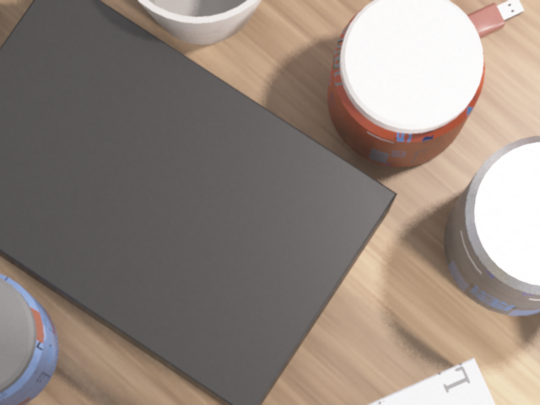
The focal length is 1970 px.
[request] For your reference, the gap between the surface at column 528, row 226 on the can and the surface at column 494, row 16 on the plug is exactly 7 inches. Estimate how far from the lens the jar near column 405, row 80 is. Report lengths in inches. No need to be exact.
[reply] 41
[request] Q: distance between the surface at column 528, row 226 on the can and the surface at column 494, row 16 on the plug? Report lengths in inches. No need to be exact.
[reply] 7
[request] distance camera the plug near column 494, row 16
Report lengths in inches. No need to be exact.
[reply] 45
